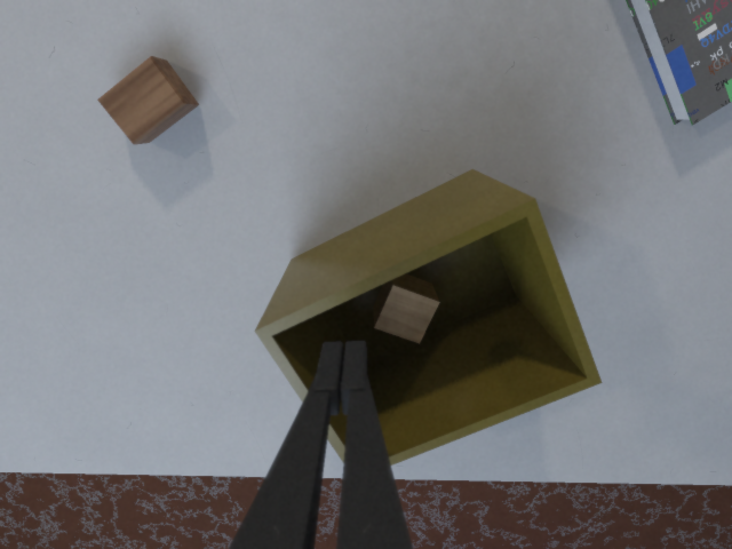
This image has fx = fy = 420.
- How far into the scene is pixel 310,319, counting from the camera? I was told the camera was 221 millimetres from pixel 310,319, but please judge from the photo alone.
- Roughly 208 millimetres
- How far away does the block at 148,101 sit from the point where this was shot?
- Roughly 192 millimetres
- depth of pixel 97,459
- Roughly 288 millimetres
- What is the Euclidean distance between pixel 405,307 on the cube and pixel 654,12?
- Roughly 173 millimetres
